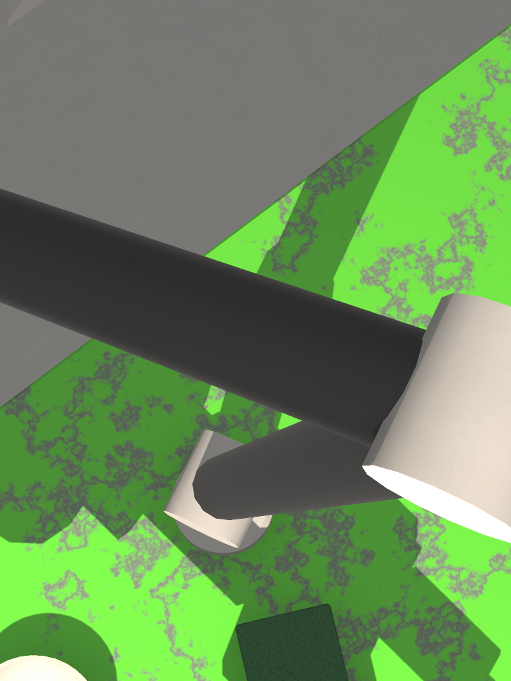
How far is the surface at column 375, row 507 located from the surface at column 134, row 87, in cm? 84.3 centimeters
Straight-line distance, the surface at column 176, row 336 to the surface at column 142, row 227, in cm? 131.9 centimeters
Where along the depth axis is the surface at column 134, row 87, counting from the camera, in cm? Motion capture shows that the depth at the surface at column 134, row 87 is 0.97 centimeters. It looks closer to 190.4 centimeters, so I'd double-check that 0.97 centimeters.
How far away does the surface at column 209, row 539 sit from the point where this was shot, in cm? 115.2 centimeters
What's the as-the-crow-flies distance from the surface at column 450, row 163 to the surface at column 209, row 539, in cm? 32.3 centimeters
